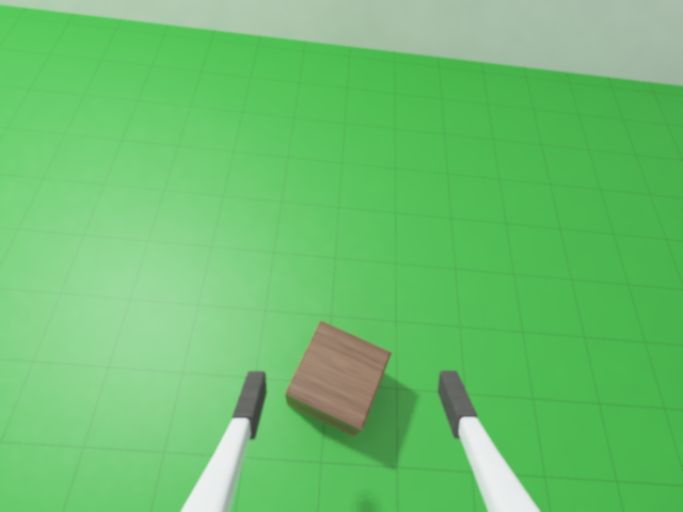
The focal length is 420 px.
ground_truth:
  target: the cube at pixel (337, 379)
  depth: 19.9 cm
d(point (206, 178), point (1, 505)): 20.8 cm
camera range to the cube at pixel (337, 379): 19.9 cm
